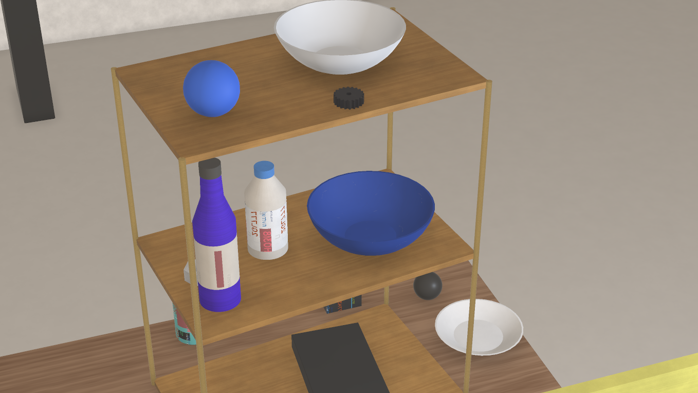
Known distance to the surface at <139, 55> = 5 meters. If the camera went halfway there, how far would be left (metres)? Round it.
That comes to 2.5 meters.
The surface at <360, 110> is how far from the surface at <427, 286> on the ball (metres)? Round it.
0.7 meters
